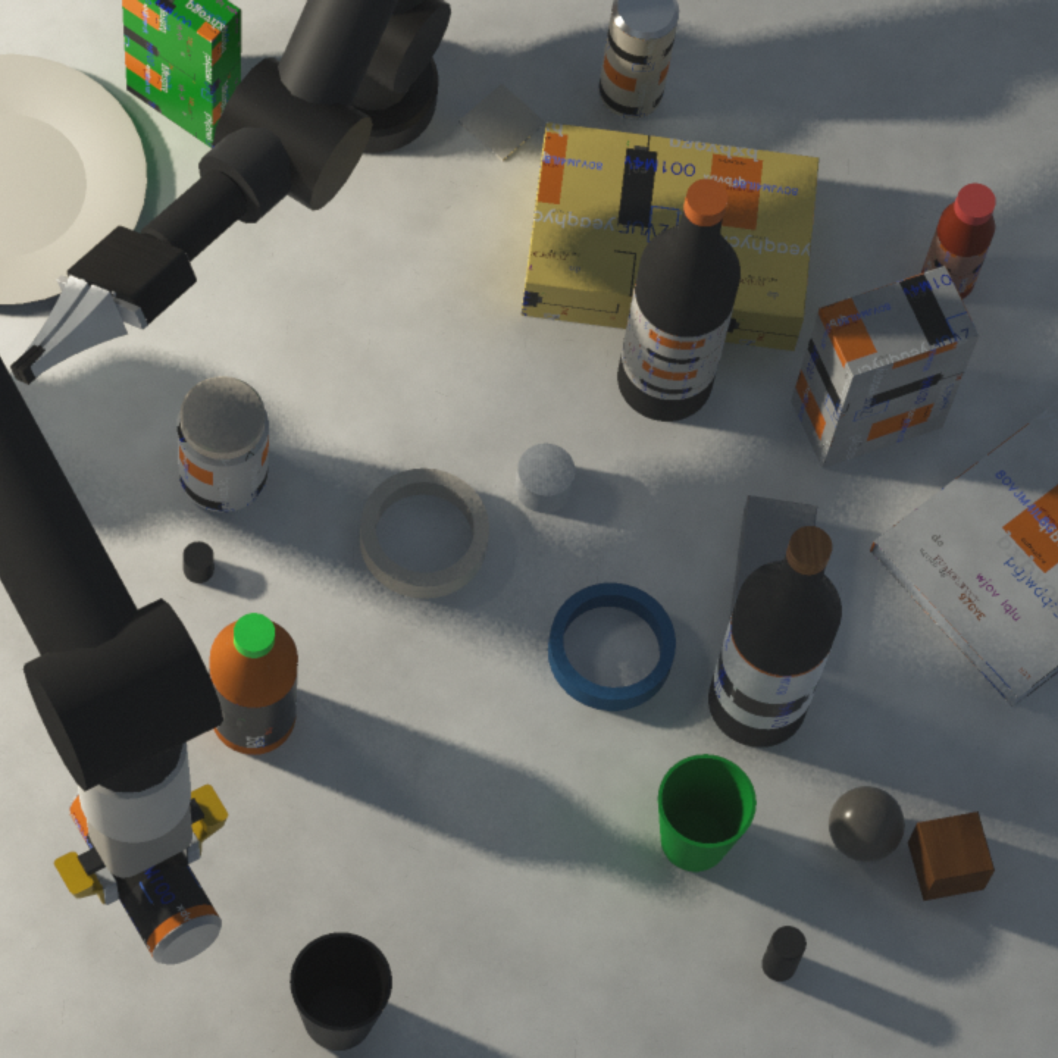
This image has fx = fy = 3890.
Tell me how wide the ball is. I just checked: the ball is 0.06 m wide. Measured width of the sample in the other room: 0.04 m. 0.06 m
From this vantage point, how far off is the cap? Around 3.23 m
